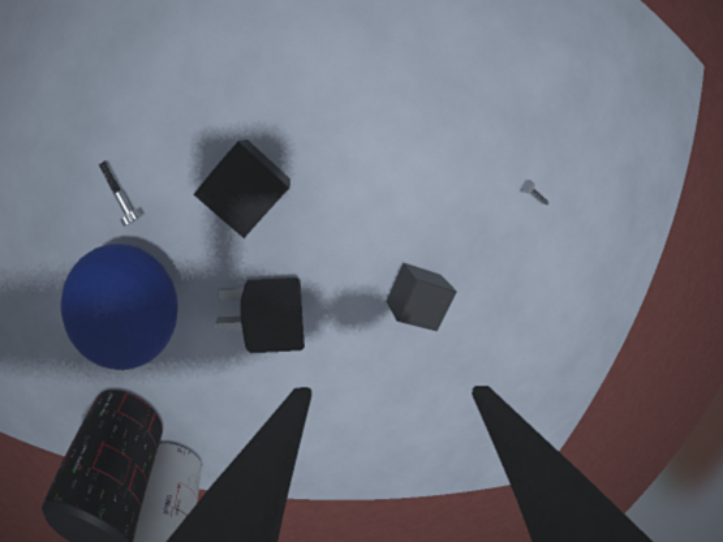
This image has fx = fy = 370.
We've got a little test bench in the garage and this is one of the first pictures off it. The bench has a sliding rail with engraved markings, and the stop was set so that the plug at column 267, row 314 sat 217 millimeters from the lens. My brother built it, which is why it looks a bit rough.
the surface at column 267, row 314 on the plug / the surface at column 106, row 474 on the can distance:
177 millimeters
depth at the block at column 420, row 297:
247 millimeters
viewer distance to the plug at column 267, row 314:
217 millimeters
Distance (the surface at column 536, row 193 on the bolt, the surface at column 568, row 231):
60 millimeters
